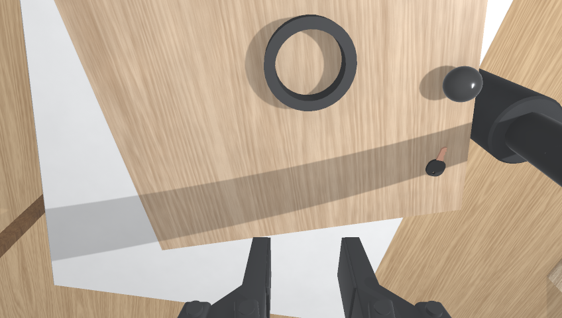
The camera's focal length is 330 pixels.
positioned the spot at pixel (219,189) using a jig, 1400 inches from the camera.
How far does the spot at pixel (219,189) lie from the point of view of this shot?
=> That 1400 inches doesn't fit this picture. I'd estimate 17.8 inches.
